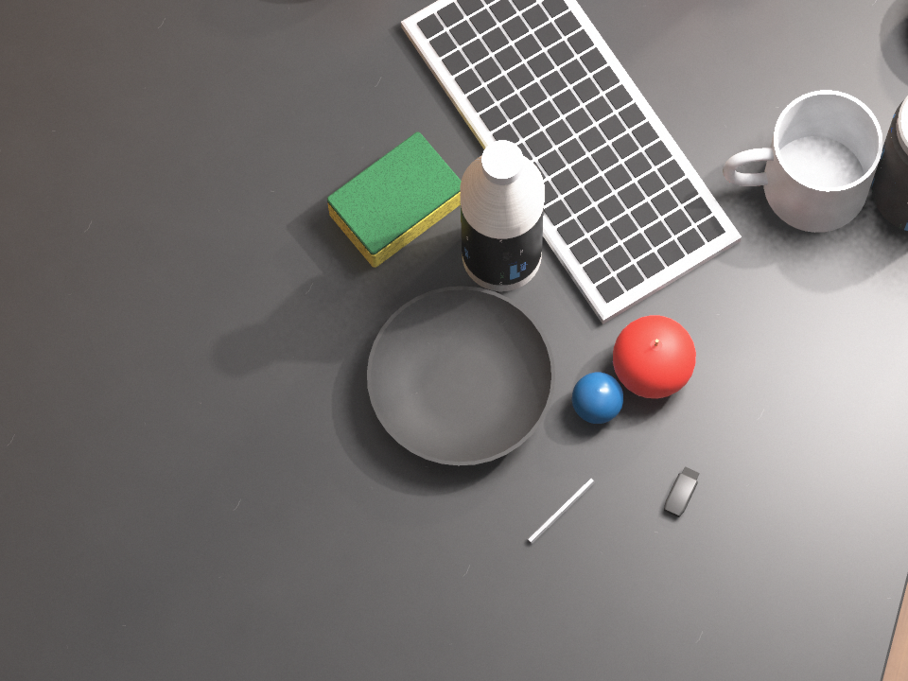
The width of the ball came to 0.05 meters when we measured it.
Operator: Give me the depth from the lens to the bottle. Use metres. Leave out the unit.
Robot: 2.77
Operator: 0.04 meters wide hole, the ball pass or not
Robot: no
